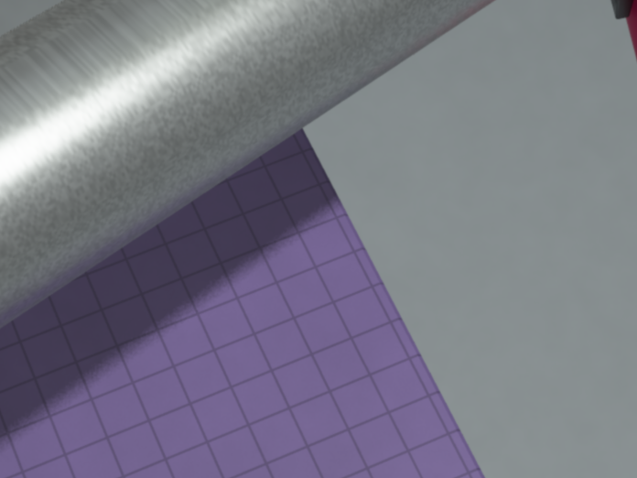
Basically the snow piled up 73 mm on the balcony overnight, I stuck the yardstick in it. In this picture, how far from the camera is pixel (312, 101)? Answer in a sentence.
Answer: Measured from the camera, pixel (312, 101) is 376 mm away.
